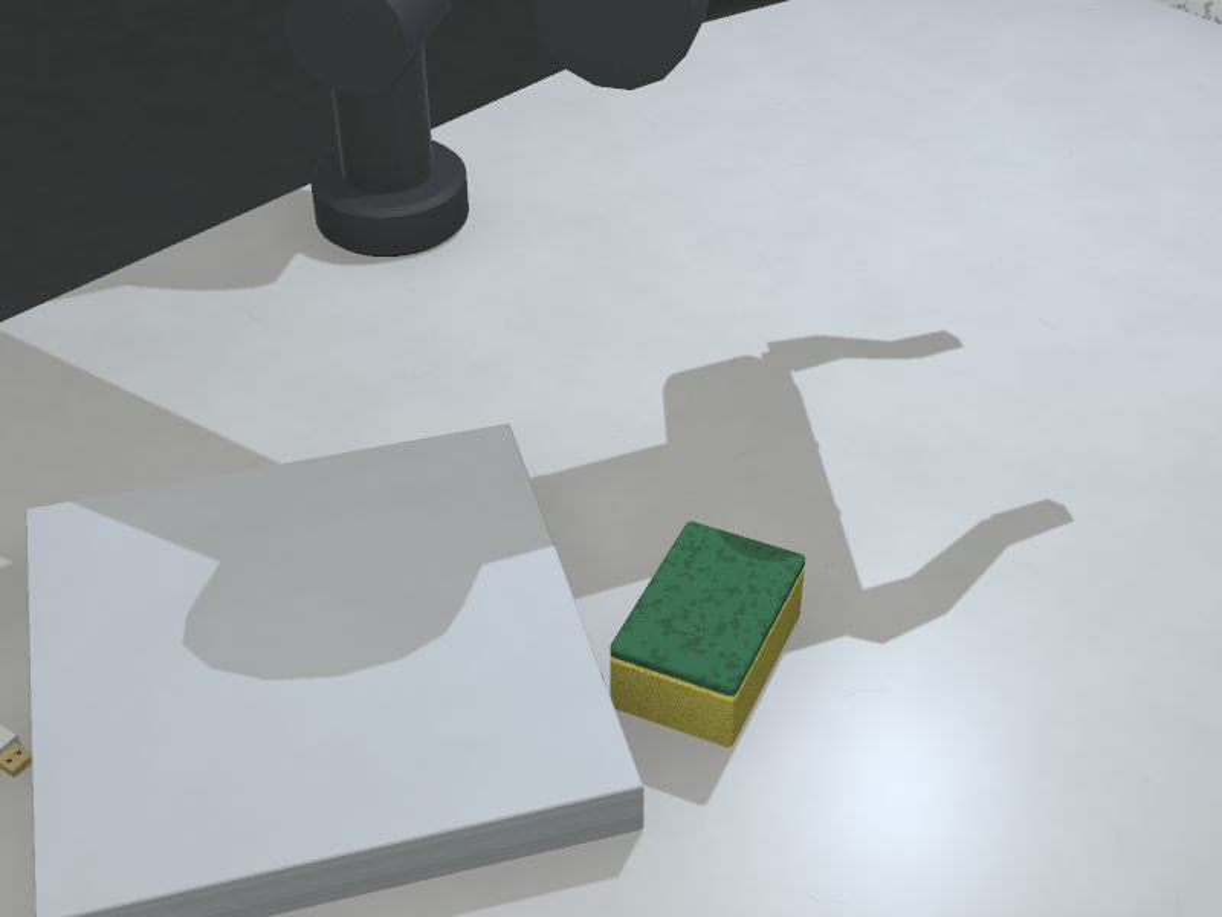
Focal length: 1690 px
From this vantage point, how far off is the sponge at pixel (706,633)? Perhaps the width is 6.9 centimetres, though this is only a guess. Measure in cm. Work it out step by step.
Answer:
Real size ≈ 6.7 cm
Edges: (640, 598), (773, 664)
Size in the image = √((773 − 640)² + (664 − 598)²) = 148 px
Distance = focal length × real size ÷ size in the image = 1690 × 6.7 ÷ 148 = 76.5 cm
